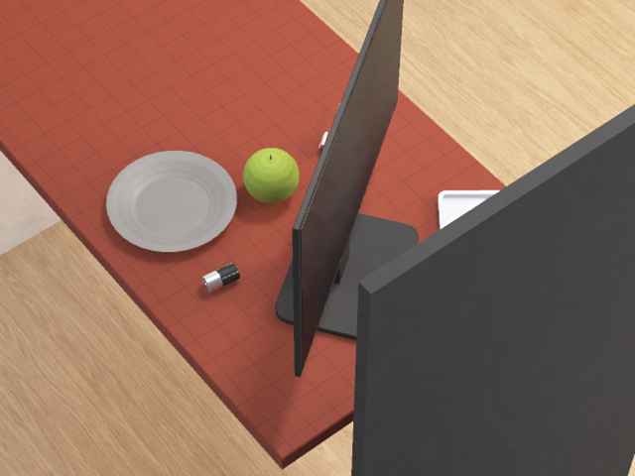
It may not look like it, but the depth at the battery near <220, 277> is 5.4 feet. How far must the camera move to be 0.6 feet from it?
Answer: 4.8 feet.
